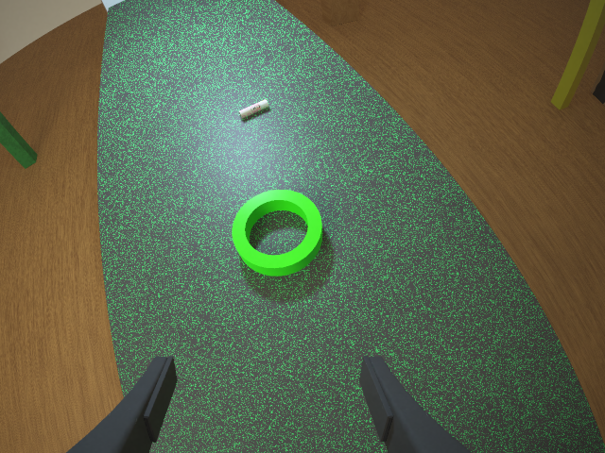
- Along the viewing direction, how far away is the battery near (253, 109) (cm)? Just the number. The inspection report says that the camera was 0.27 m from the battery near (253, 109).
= 27
